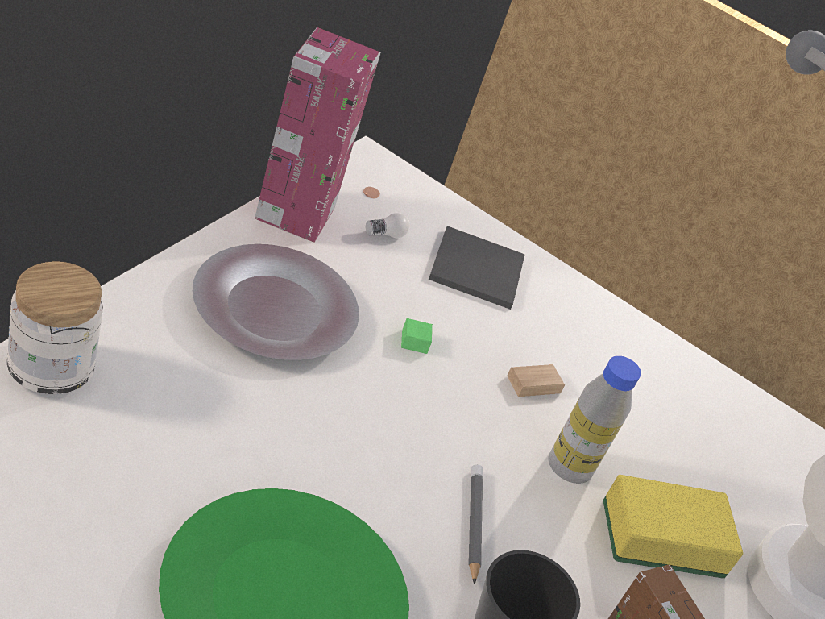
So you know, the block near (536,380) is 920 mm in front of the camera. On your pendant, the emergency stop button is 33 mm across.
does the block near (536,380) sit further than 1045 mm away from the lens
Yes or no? No
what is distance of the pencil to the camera That's 802 mm.
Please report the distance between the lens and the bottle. The depth is 825 mm.
